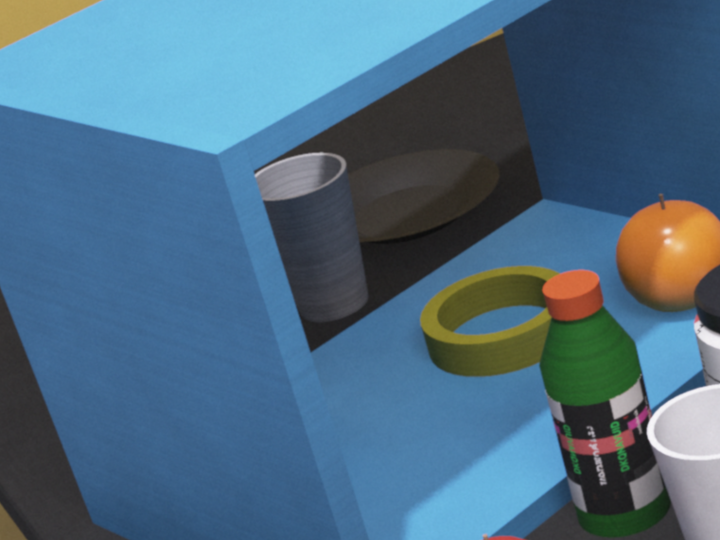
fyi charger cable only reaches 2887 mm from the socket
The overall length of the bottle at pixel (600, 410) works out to 151 mm.
